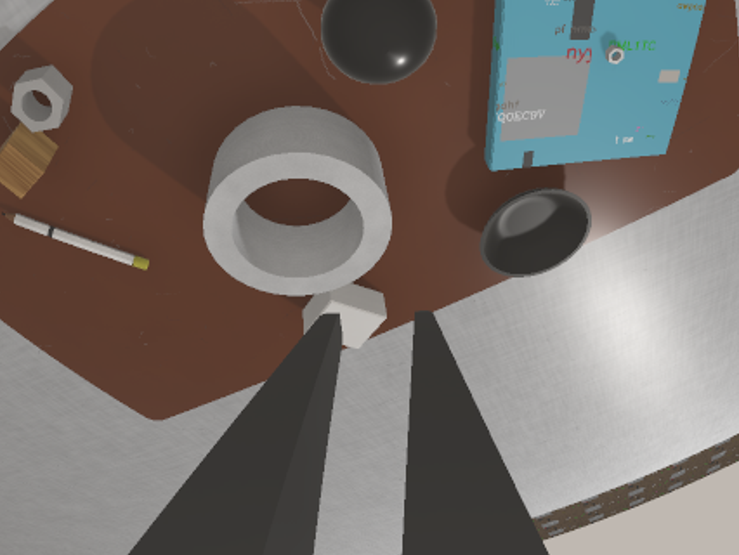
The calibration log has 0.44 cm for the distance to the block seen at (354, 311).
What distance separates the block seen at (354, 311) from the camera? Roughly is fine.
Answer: About 41 cm, going by the photo. Is 0.44 cm a typo?
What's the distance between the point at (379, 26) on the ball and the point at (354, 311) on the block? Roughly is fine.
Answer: 23 cm
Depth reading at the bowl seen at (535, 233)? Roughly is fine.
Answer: 40 cm
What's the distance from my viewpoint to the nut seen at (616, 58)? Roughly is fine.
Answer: 28 cm
